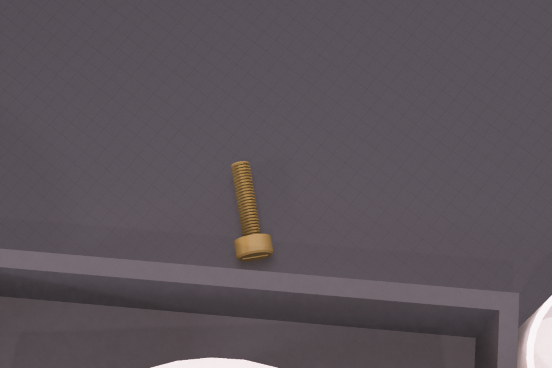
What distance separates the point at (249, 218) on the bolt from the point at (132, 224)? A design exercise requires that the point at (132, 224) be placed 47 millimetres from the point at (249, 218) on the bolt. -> 62 millimetres.
